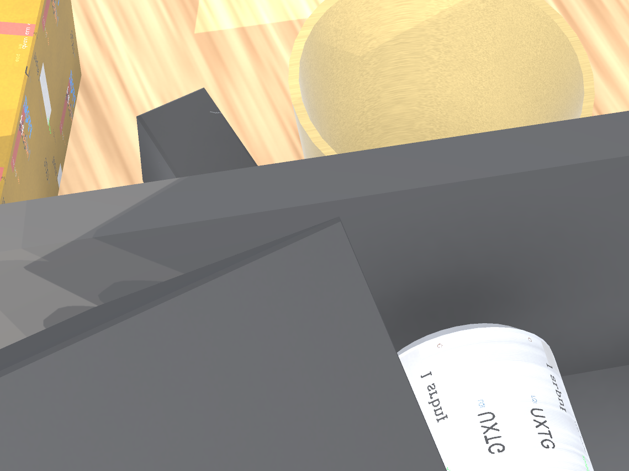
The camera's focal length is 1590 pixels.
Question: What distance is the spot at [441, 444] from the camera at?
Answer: 0.398m

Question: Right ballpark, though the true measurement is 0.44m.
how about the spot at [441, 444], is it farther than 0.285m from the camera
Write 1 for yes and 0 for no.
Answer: 1

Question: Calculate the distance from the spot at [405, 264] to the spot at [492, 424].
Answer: 0.054m

